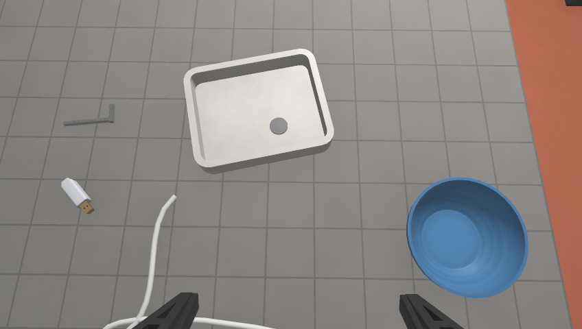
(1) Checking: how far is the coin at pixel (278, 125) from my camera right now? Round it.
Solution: 0.42 meters
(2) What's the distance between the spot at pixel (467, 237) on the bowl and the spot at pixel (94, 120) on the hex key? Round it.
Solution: 0.44 meters
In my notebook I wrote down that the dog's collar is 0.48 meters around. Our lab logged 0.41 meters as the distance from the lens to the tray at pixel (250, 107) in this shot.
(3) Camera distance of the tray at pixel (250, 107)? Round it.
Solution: 0.41 meters
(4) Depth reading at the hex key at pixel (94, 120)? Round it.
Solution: 0.4 meters
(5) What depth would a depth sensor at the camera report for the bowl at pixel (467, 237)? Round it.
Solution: 0.36 meters
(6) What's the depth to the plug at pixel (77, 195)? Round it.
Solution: 0.37 meters
